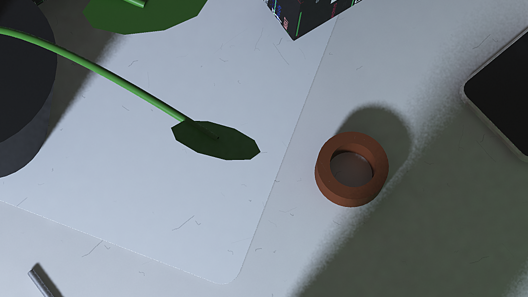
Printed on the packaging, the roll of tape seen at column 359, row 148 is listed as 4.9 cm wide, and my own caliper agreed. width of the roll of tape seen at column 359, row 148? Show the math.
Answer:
Physical size = 4.9 cm (your figure)
So the width is 4.9 cm.
